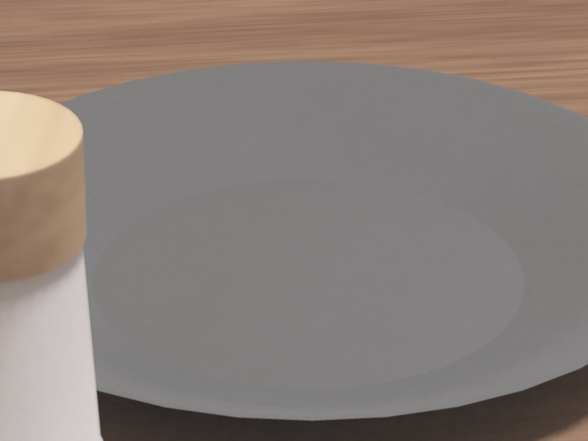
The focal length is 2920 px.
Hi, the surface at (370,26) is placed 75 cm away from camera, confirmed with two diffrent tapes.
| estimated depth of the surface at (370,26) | 75 cm. |
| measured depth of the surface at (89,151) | 66 cm. |
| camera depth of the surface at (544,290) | 62 cm. |
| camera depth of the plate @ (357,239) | 64 cm. |
